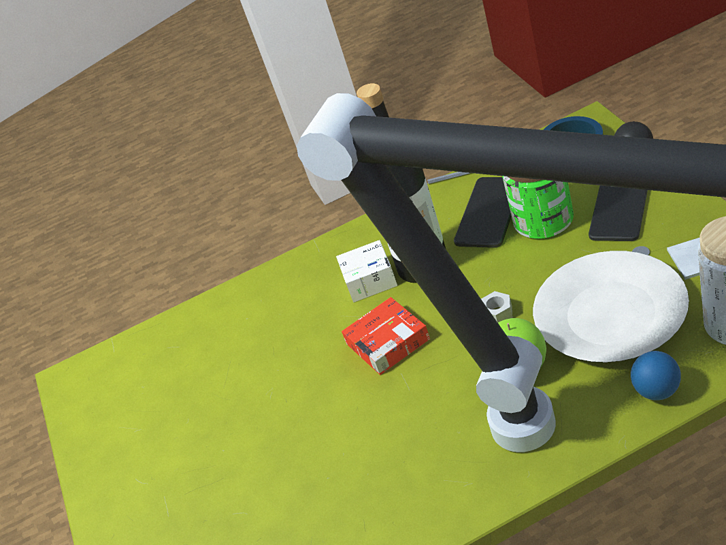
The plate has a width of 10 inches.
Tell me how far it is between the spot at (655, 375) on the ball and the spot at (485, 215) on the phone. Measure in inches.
Around 22.2 inches.
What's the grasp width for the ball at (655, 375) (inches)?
Around 2.9 inches.
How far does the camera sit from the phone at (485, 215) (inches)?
Around 80.1 inches.
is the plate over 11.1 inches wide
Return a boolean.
False
